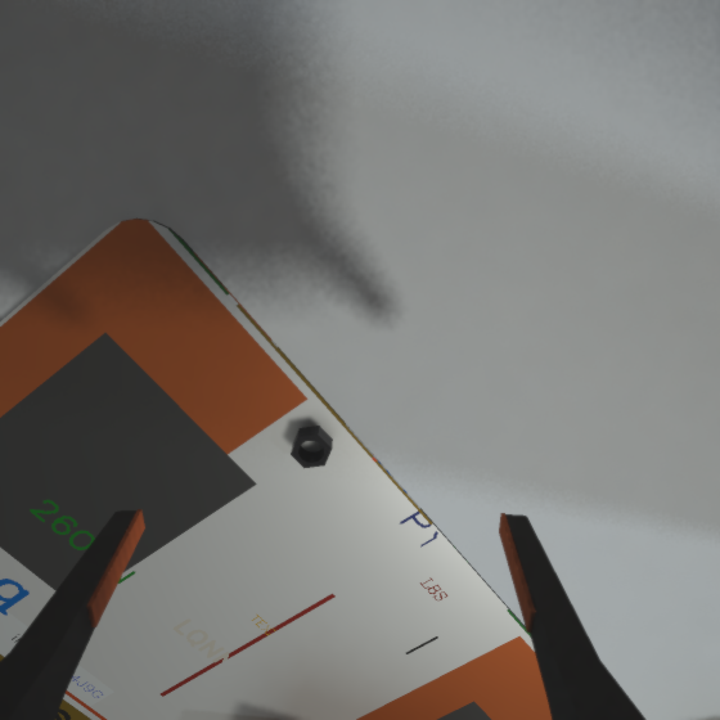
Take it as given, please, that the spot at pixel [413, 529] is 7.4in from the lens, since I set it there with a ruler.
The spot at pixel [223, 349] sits 6.4in from the camera.
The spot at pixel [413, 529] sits 7.4in from the camera.
